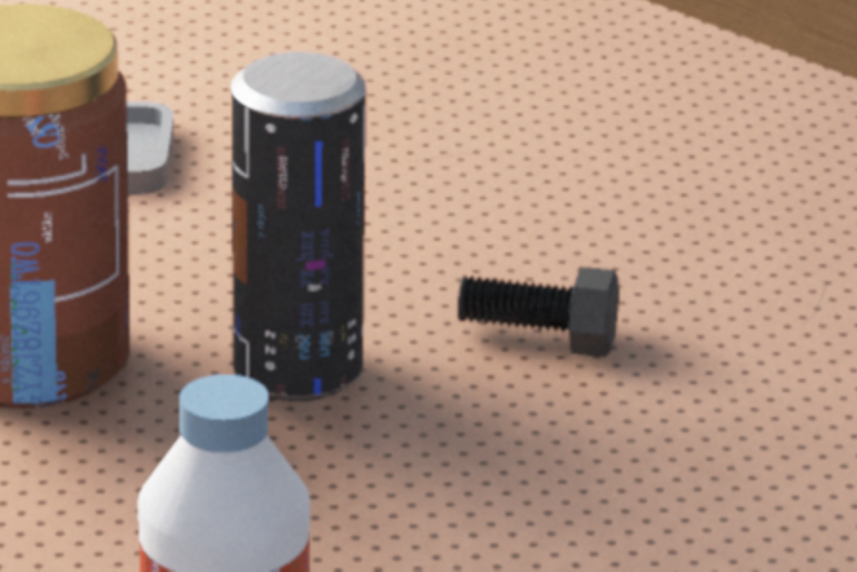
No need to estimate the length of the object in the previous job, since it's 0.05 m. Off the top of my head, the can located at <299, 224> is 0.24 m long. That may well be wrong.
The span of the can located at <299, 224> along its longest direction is 0.14 m.
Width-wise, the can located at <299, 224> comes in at 0.05 m.
